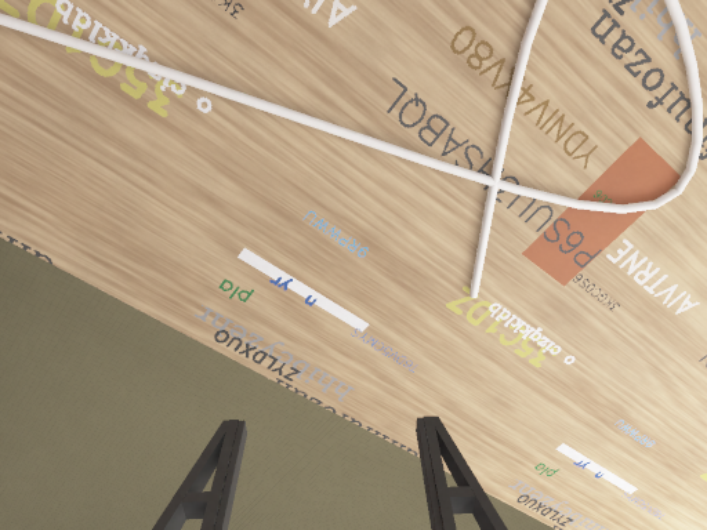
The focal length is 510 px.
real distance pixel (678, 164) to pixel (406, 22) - 21.7cm
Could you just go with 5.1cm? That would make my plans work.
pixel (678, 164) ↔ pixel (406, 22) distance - 21.7cm
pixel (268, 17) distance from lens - 30.3cm
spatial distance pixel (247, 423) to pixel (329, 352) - 135.7cm
